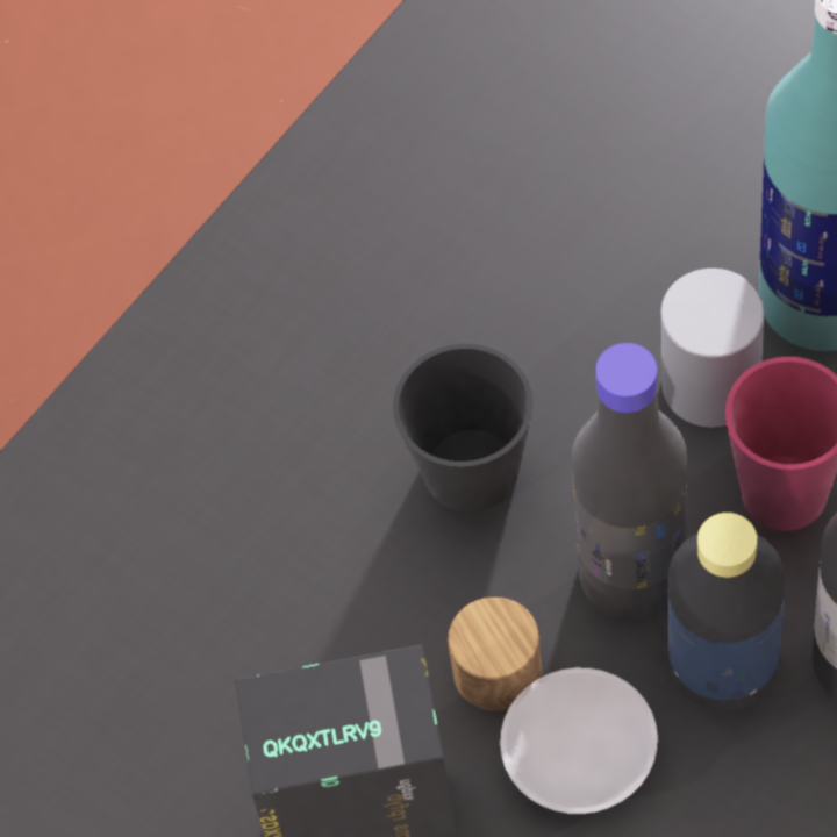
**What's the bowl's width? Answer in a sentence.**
Width-wise, the bowl comes in at 8 centimeters.

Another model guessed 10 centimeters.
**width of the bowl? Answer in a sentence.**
The bowl has a width of 8 centimeters.

